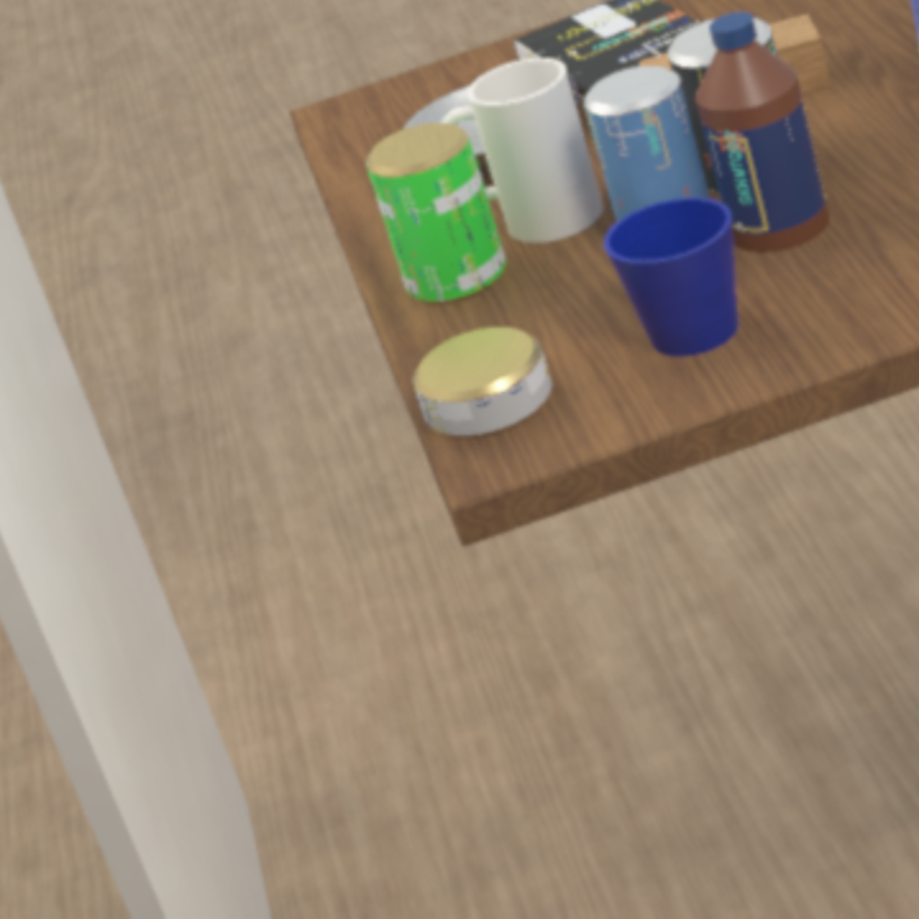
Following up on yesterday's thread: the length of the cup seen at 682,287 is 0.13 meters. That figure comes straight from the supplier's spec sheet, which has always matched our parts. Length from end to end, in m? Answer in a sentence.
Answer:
The longest visible dimension of the cup seen at 682,287 is 0.13 m.
